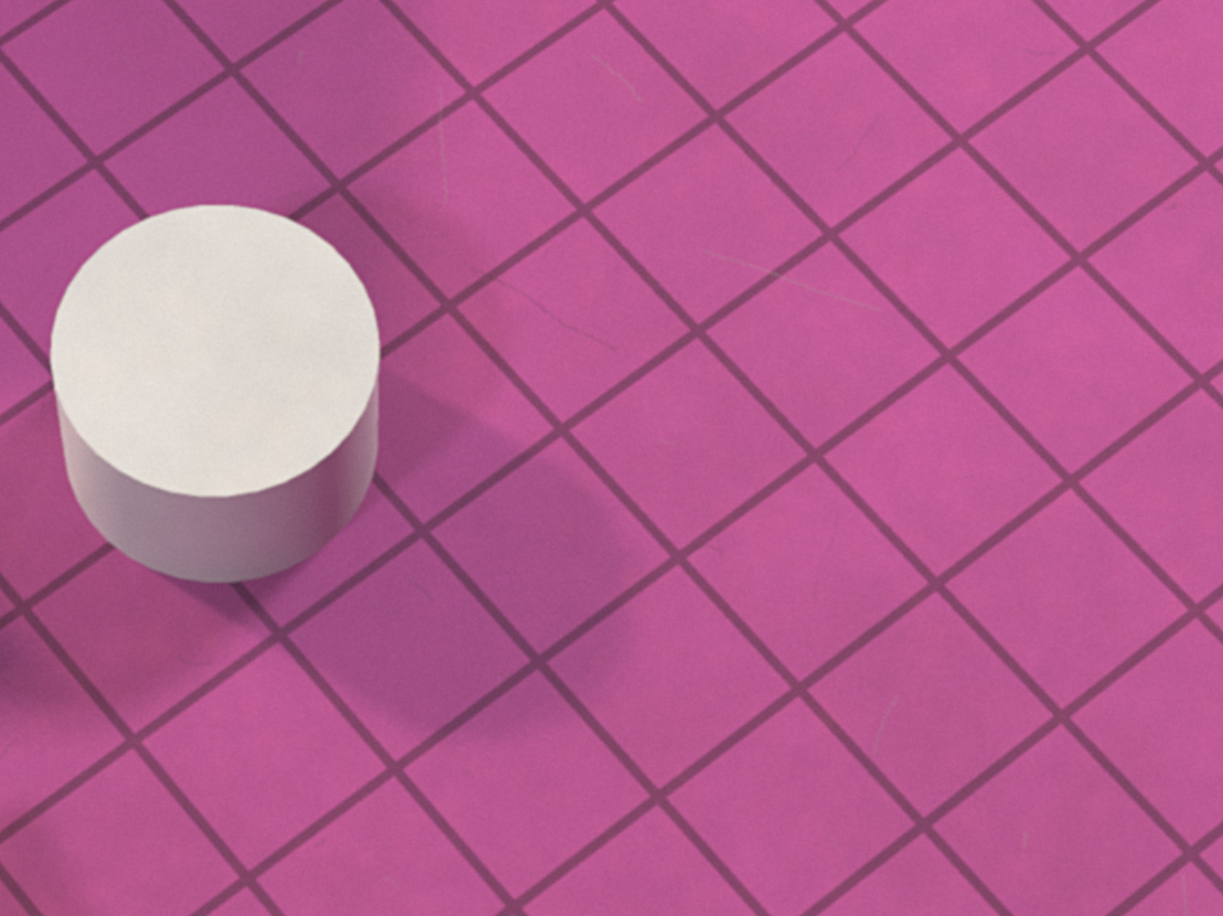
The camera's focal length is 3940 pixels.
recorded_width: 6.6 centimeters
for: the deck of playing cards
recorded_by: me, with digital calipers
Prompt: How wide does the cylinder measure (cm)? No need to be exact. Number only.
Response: 4

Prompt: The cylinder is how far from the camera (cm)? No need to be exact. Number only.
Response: 55

